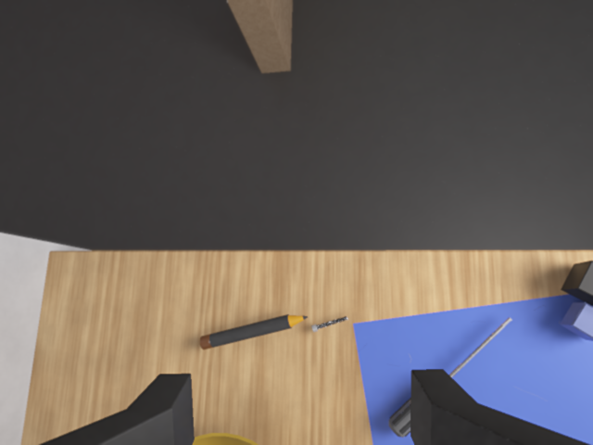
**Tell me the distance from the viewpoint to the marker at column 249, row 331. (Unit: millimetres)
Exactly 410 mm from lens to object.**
410 mm

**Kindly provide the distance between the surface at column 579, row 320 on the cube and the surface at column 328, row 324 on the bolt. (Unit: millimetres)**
~223 mm

